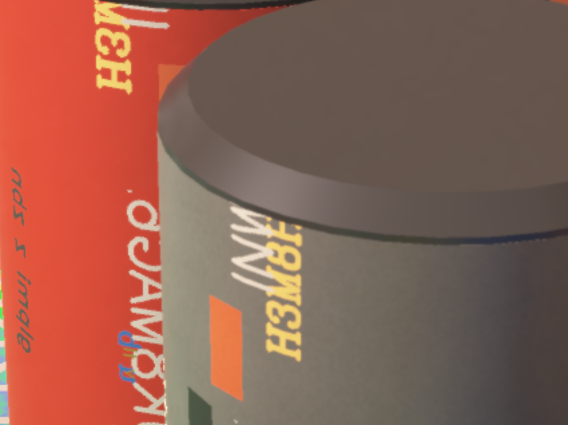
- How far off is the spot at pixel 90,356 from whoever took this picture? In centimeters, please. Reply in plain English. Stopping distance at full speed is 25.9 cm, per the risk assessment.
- The camera is separated from the spot at pixel 90,356 by 40.6 cm.
